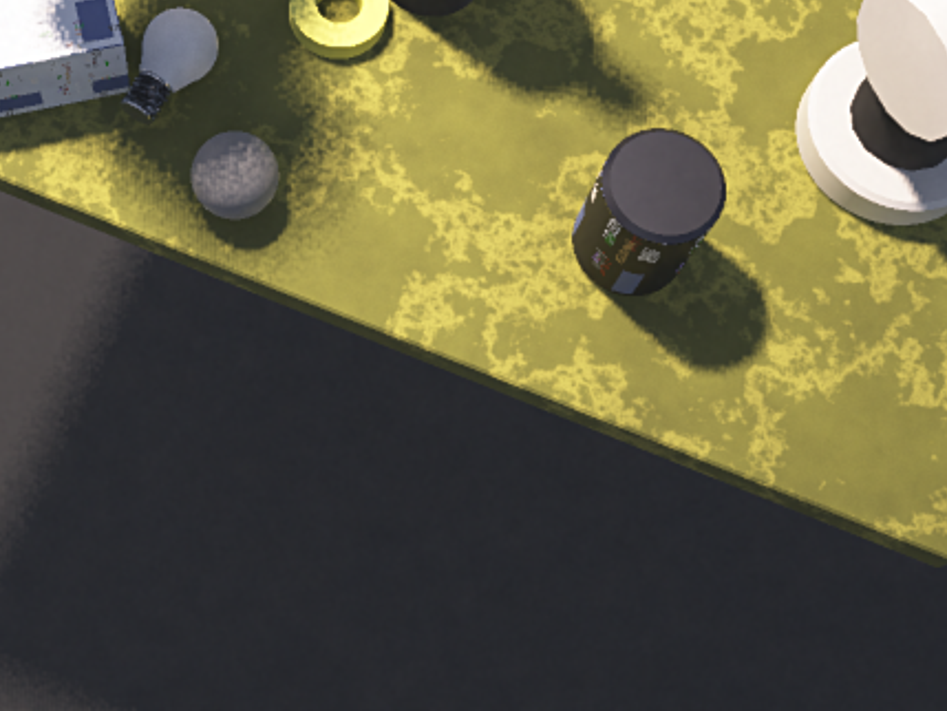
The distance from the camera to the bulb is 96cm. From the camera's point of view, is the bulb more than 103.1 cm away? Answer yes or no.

No

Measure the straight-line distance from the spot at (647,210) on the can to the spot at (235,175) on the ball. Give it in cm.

21.3 cm

